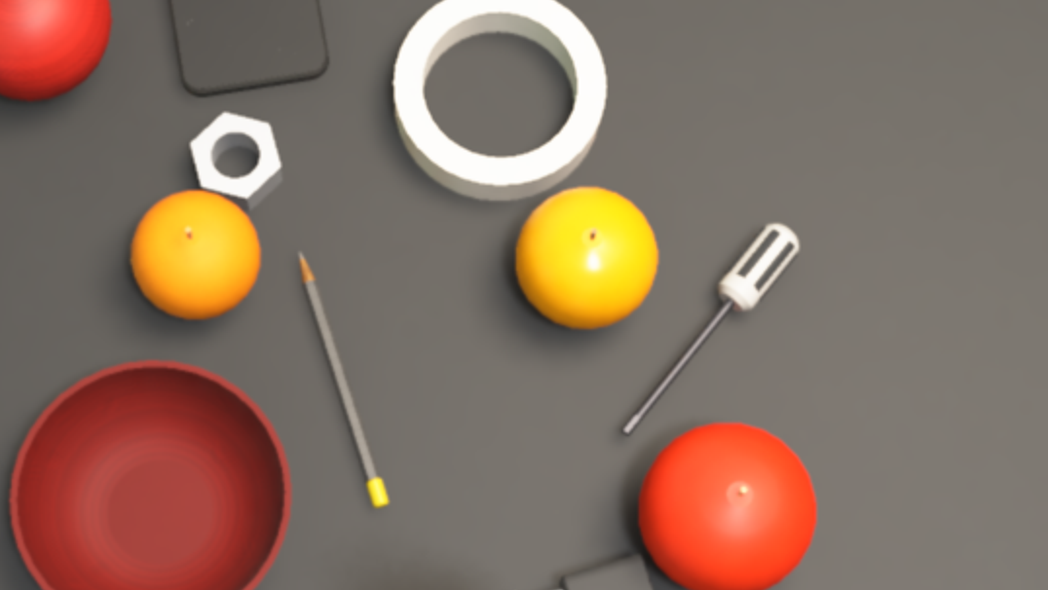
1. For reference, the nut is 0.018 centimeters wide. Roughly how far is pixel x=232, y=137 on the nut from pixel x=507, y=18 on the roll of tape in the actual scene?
Straight line: 14.7 centimeters.
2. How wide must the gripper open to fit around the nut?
It looks closer to 3.7 centimeters, so I'd double-check that 0.018 centimeters.
